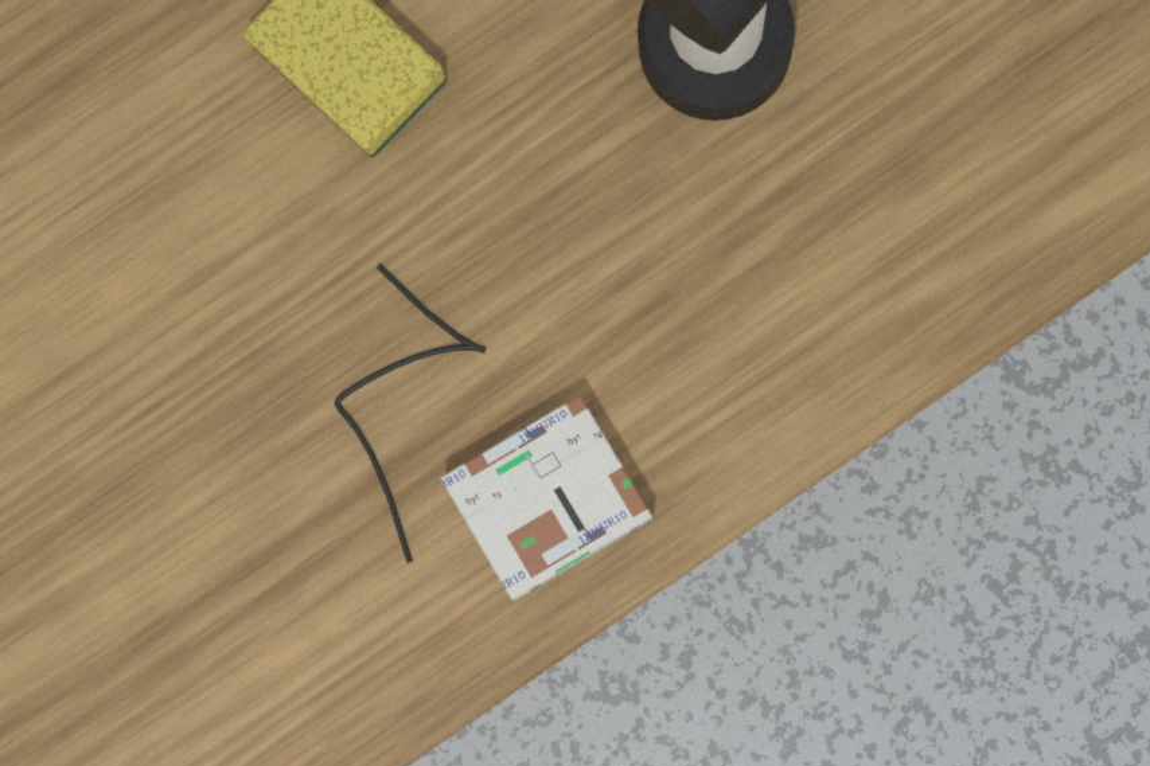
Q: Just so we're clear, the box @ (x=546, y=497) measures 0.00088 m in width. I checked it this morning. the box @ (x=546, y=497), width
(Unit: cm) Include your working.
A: 0.00088 m can't be right, so I'll go by the picture.
Depth ~ 100.7 cm
Edges: (477, 539), (616, 457)
Apparent size = sqrt((616 - 477)**2 + (539 - 457)**2) = 161 px
Focal length ~ 1970 px
Actual size = depth * apparent size / focal length = 100.7 * 161 / 1970 = 8.2 cm
